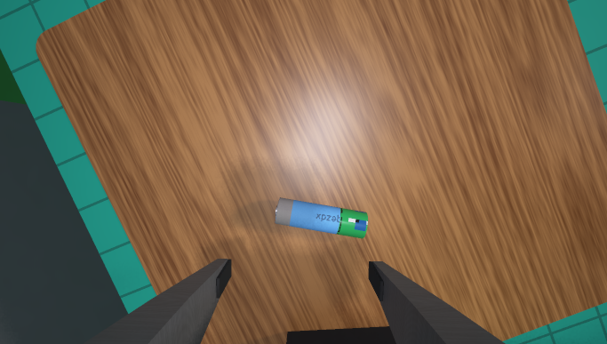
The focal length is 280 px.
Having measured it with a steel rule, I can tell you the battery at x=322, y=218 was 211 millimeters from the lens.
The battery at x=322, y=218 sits 211 millimeters from the camera.
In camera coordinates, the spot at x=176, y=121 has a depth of 227 millimeters.
